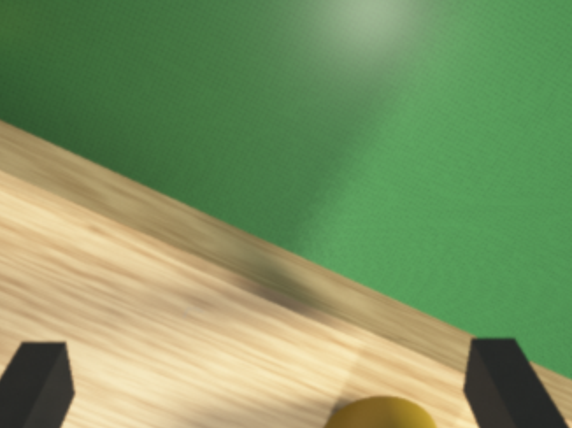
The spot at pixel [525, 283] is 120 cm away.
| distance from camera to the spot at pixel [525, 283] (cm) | 120 |
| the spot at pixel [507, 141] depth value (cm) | 108 |
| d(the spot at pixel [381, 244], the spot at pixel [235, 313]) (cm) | 104 |
